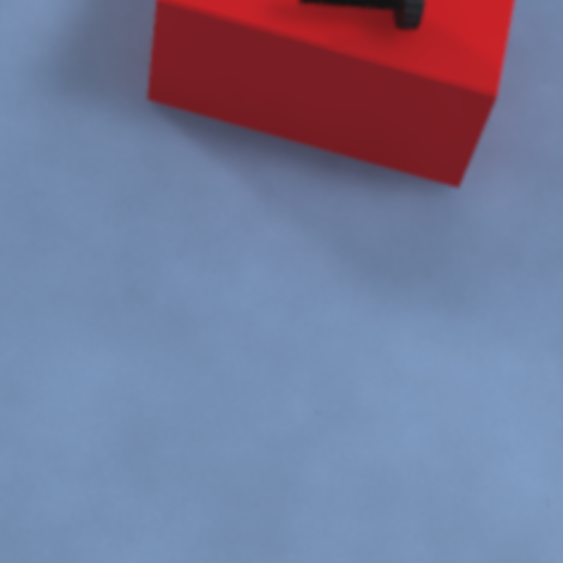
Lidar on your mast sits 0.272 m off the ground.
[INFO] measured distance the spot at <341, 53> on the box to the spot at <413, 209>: 0.048 m
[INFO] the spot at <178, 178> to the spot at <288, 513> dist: 0.096 m
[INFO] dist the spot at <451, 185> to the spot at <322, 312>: 0.057 m
